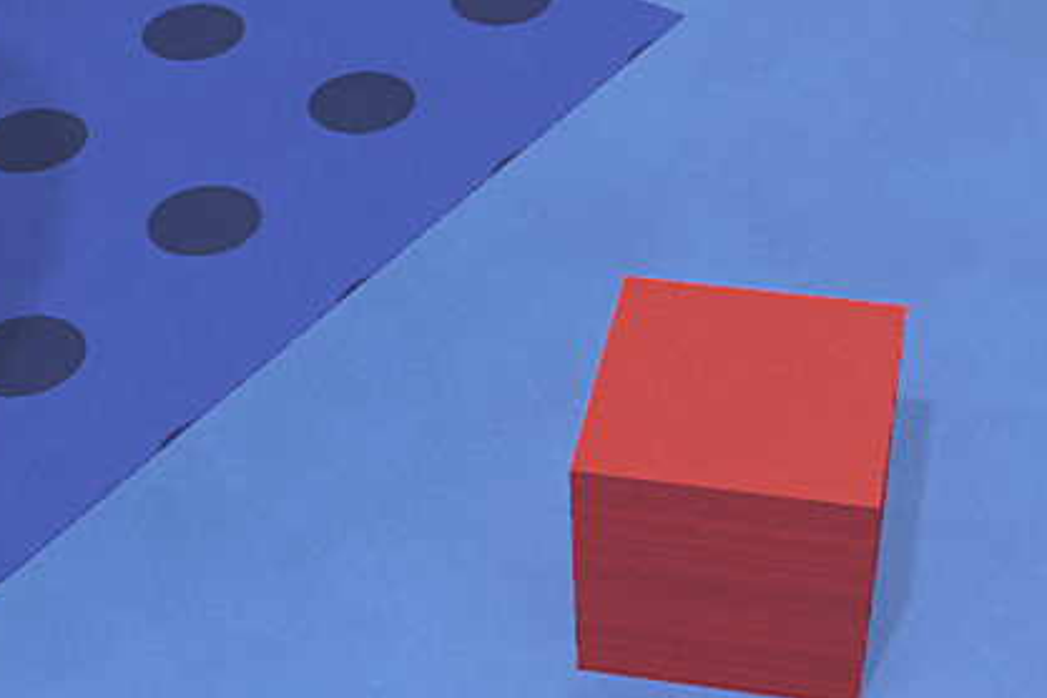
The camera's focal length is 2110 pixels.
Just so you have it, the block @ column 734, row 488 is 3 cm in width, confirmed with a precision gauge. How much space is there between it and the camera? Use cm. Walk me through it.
Actual size ~ 3.0 cm (from the question)
Endpoints: (570, 472), (882, 506)
Apparent size = sqrt((882 - 570)**2 + (506 - 472)**2) = 314 px
Distance = focal length * actual size / apparent size = 2110 * 3.0 / 314 = 20.2 cm
